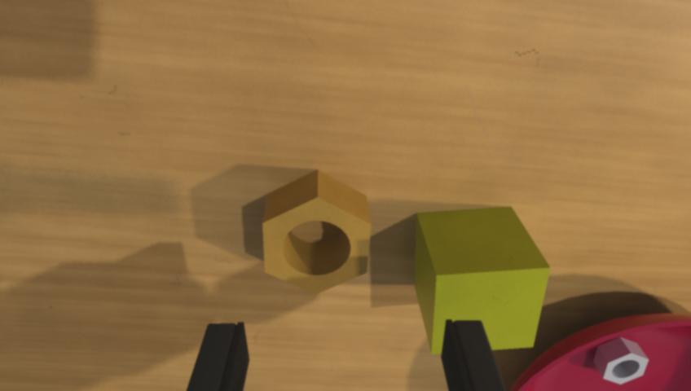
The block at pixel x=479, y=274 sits 0.16 m from the camera.
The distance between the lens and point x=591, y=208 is 0.2 m.
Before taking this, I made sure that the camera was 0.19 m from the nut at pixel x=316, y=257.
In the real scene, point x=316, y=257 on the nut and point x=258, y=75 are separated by 0.07 m, point to point.
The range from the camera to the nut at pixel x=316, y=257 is 0.19 m.
